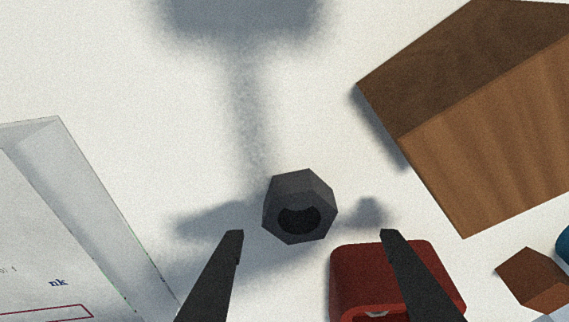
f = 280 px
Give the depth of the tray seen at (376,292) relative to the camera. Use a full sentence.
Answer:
The distance from the camera to the tray seen at (376,292) is 0.167 m.
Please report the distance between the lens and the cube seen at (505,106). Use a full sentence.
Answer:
The z-distance from the camera to the cube seen at (505,106) is 0.079 m.
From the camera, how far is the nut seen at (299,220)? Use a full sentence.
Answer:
The camera is separated from the nut seen at (299,220) by 0.173 m.
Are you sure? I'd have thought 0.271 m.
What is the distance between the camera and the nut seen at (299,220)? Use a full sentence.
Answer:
The z-distance from the camera to the nut seen at (299,220) is 0.173 m.
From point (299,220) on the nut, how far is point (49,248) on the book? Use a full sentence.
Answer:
The segment joining point (299,220) on the nut and point (49,248) on the book has a length of 0.132 m.
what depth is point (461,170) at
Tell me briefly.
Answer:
The distance between the lens and point (461,170) is 0.092 m.
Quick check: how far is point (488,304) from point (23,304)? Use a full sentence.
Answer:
A string stretched from point (488,304) to point (23,304) would measure 0.349 m.
